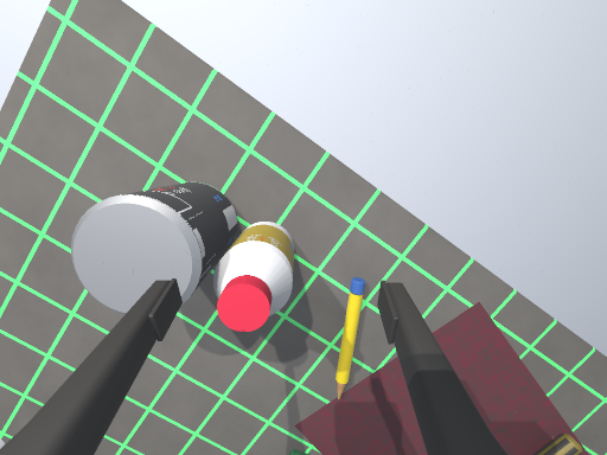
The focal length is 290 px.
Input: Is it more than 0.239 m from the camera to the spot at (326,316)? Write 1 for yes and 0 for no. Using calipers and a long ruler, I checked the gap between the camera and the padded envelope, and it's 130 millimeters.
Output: 1
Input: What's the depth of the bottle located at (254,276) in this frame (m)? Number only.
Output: 0.176
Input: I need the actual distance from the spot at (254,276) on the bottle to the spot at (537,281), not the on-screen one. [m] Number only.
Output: 1.193
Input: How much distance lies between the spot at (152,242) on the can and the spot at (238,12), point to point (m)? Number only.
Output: 0.899
